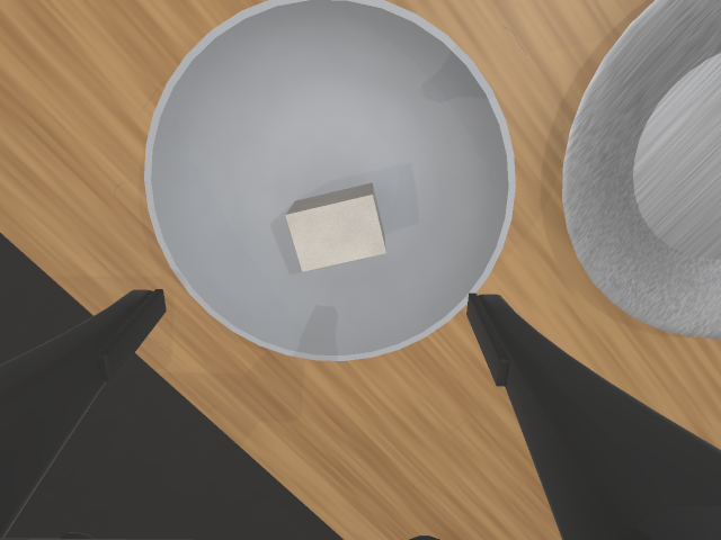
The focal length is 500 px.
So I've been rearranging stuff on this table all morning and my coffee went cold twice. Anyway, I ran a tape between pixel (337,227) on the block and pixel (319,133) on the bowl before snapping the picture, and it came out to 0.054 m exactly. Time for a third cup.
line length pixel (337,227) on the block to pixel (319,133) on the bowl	0.054 m
